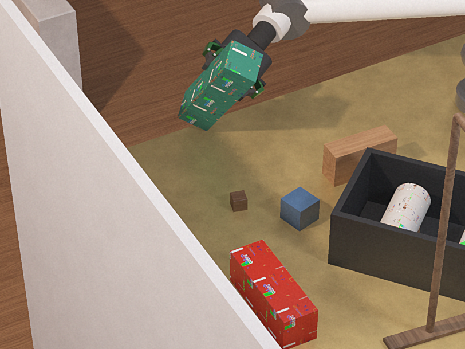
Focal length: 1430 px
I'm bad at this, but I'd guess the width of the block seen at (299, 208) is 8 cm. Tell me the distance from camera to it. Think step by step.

True span ≈ 7.6 cm
Edges: (282, 197), (316, 219)
Span in the image = √((316 - 282)² + (219 - 197)²) = 40 px
Distance from the camera = focal length · true span / span in the image = 1430 · 7.6 / 40 = 271.7 cm
